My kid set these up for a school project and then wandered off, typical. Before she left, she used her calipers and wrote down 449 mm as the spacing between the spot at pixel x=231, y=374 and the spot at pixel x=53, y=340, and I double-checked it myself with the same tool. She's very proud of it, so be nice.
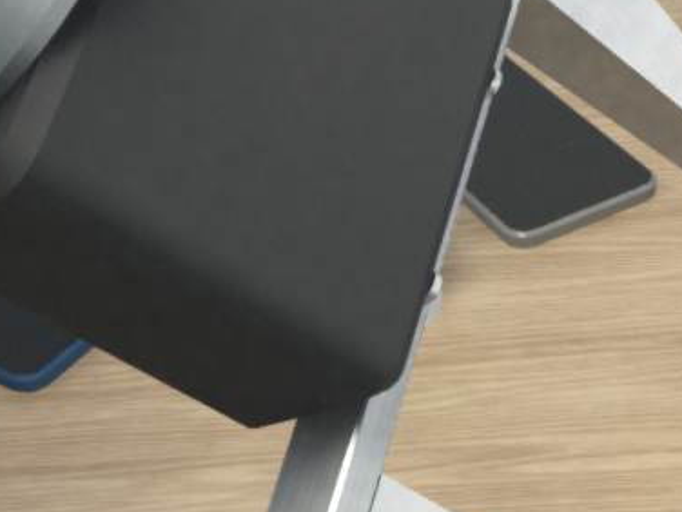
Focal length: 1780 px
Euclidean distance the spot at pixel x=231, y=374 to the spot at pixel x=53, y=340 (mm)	449
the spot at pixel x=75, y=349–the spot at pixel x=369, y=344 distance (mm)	457
